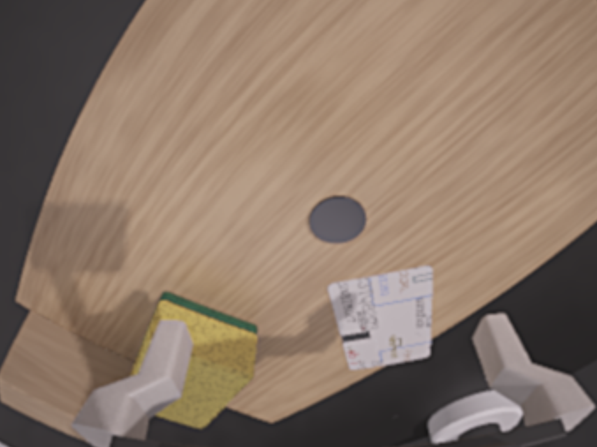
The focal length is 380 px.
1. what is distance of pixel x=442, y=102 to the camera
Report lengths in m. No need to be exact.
0.13 meters
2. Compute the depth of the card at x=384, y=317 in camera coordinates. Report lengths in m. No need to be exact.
0.2 meters
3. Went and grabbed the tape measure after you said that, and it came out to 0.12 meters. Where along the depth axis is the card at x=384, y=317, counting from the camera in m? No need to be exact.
0.12 meters
